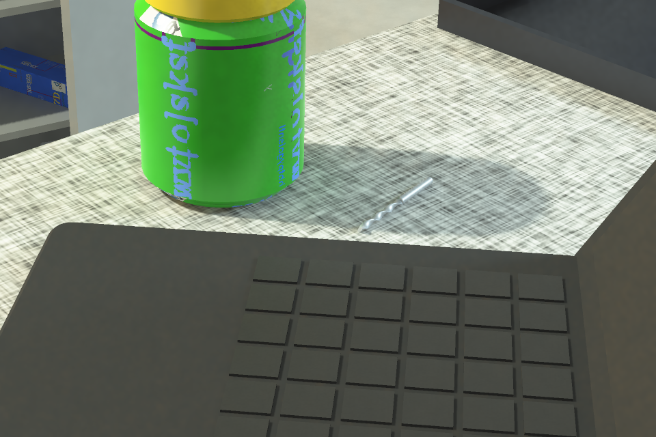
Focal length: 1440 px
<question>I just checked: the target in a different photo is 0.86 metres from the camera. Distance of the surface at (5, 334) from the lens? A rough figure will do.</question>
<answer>around 0.49 metres</answer>
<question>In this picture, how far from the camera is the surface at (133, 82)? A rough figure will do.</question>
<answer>around 1.78 metres</answer>
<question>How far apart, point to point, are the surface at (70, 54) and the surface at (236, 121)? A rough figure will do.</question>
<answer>around 1.15 metres</answer>
